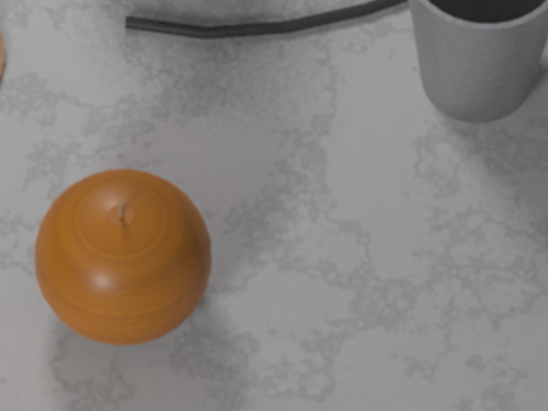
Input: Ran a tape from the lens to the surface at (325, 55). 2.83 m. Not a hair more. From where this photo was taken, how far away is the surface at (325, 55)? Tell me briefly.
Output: The z-distance from the camera to the surface at (325, 55) is 2.83 m.
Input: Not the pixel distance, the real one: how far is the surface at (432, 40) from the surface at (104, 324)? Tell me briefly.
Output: The straight-line distance between the surface at (432, 40) and the surface at (104, 324) is 0.27 m.
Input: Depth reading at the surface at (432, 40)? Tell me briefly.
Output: Measured from the camera, the surface at (432, 40) is 2.73 m away.
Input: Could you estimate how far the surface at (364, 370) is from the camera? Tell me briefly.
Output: The camera is separated from the surface at (364, 370) by 2.71 m.
